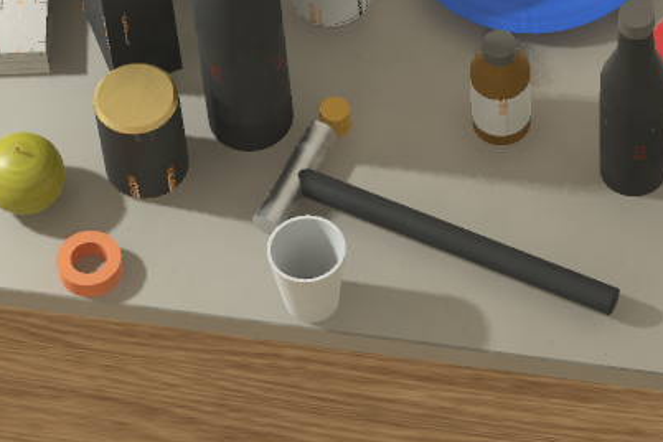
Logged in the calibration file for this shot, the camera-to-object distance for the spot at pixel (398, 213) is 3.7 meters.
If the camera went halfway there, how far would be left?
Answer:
That would be 1.85 meters.
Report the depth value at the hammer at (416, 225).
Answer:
3.69 meters.
